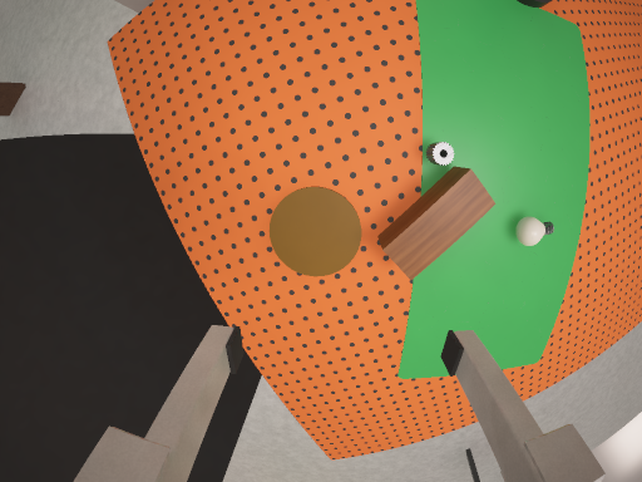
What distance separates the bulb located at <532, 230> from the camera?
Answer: 23 cm
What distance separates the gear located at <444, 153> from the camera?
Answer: 23.3 cm
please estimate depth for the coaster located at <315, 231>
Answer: 27.8 cm
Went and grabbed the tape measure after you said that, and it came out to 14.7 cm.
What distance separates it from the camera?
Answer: 14.7 cm
